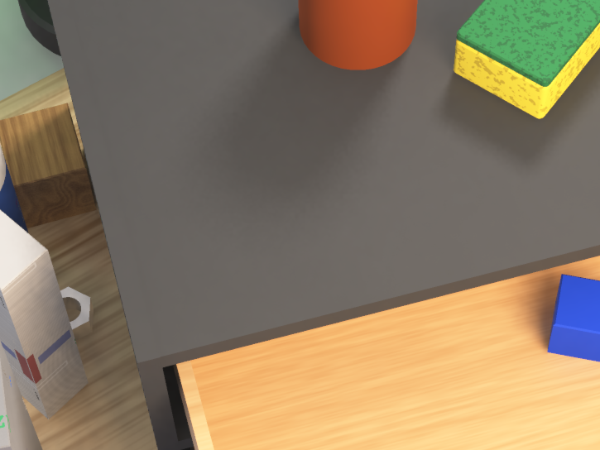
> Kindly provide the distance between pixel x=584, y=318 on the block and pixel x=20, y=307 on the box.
It comes to 338 mm.
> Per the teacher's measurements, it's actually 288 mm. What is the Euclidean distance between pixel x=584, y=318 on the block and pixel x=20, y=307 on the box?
I'll go with the given 288 mm.
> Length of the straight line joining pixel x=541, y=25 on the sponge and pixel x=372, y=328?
It comes to 180 mm.
